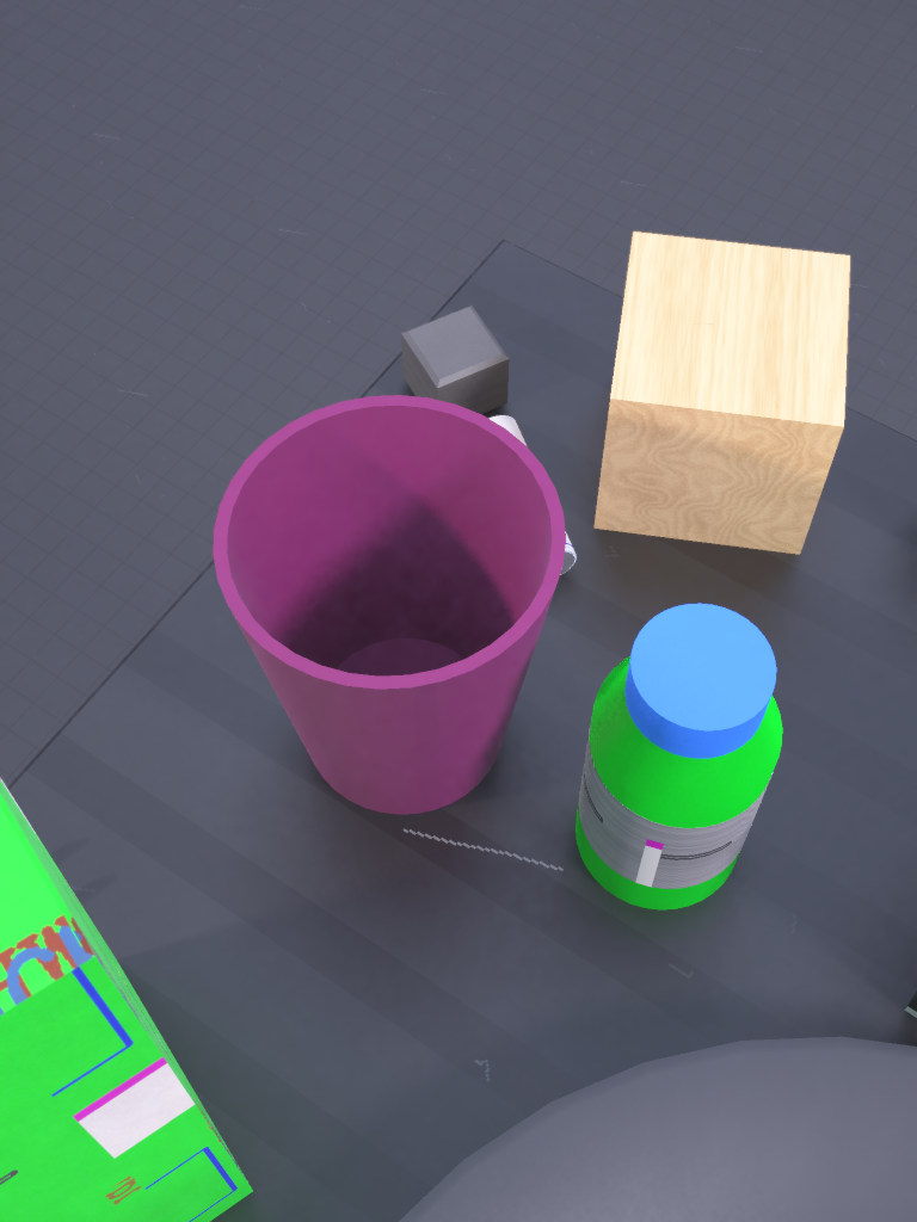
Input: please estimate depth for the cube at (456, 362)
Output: Approximately 43.7 centimeters.
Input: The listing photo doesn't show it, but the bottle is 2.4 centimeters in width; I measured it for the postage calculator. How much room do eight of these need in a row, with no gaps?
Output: 19.2 centimeters.
